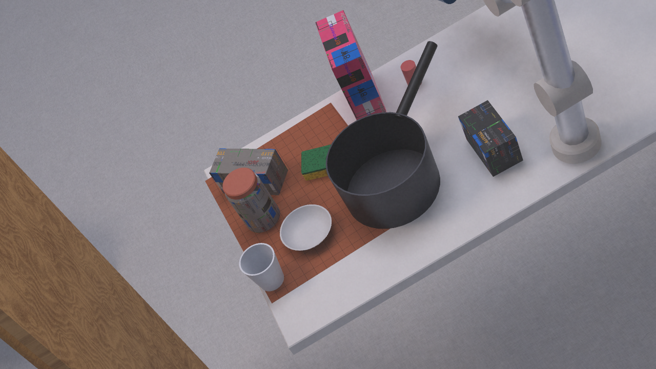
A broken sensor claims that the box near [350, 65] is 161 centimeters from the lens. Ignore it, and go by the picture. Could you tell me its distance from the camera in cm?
Its depth is about 193 centimeters.
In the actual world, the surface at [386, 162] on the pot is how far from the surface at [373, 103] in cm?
It's about 13 centimeters.
